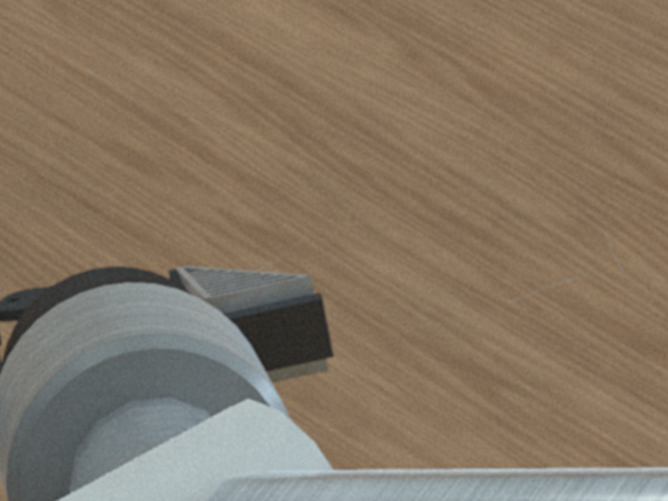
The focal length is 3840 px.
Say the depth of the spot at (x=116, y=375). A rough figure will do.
0.92 m
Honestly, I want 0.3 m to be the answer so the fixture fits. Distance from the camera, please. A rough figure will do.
0.92 m
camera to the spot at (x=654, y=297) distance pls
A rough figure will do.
1.62 m
